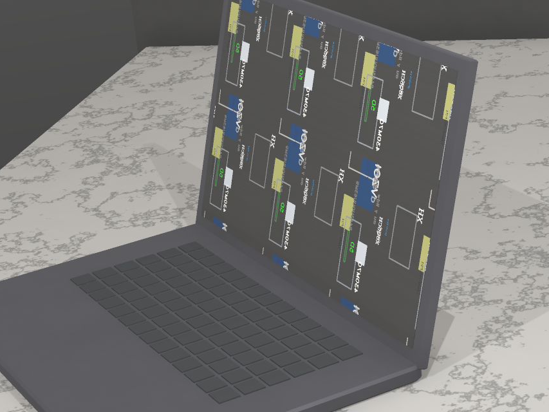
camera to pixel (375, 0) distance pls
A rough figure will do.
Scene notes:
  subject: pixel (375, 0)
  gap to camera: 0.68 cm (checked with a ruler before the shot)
About 187 cm, going by the photo. Is 0.68 cm a typo?
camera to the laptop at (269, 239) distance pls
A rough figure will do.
128 cm.
